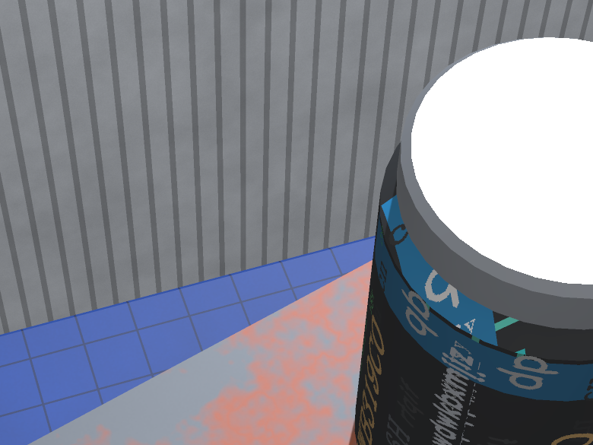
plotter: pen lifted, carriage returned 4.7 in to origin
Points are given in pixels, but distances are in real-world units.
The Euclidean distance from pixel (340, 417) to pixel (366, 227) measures 27.5 in.
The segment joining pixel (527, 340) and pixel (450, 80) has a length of 2.3 in.
